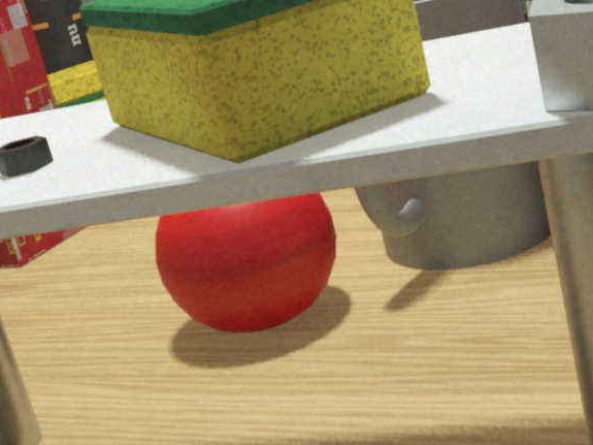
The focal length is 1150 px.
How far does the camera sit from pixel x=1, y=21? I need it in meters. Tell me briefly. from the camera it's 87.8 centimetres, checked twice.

The answer is 0.878 m.

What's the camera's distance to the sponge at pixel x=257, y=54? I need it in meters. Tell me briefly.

0.354 m from the camera.

